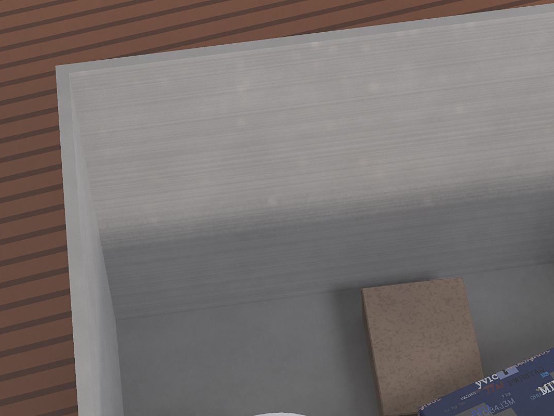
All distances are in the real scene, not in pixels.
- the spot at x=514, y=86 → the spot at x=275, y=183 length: 153mm
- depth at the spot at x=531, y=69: 1080mm
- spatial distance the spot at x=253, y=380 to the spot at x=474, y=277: 161mm
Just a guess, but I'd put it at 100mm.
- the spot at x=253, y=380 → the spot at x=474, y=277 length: 161mm
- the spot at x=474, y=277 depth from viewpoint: 1205mm
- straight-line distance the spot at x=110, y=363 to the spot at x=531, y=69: 295mm
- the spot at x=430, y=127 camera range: 1104mm
